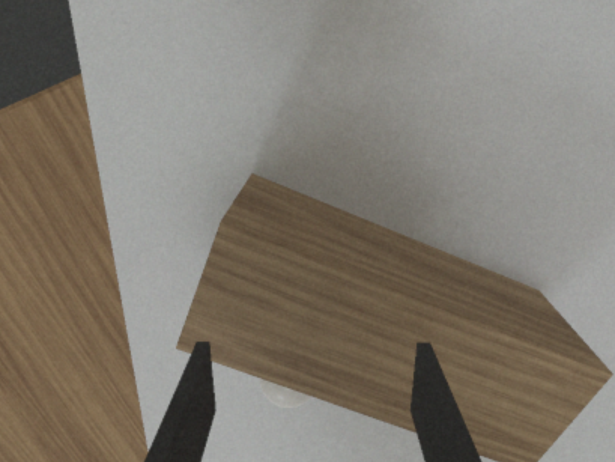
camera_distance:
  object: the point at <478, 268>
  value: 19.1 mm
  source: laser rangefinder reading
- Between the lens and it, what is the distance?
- About 19.1 cm, going by the photo. Is 19.1 mm a typo?
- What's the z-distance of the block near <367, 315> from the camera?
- About 14.1 cm.
